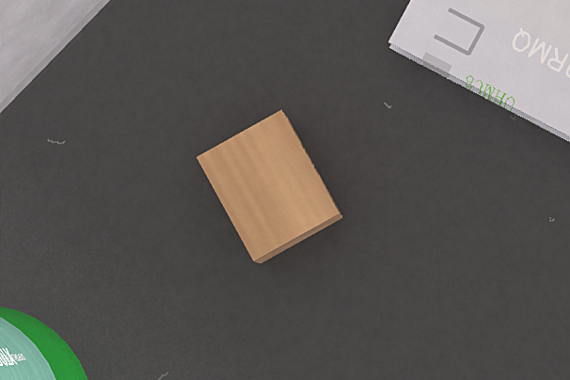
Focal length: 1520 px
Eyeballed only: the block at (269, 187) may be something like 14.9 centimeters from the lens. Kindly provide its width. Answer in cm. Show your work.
Depth ≈ 48.6 cm
Opposite edges: (226, 211), (312, 163)
Span in the image = √((312 - 226)² + (211 - 163)²) = 98 px
Actual span = depth × span in the image / focal length = 48.6 × 98 / 1520 = 3.1 cm
